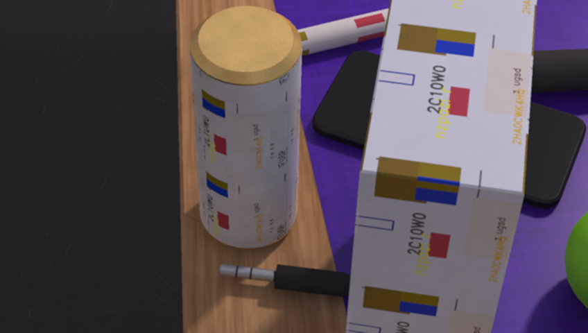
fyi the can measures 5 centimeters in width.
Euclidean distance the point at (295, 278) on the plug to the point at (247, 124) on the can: 9 centimeters
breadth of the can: 5 centimeters
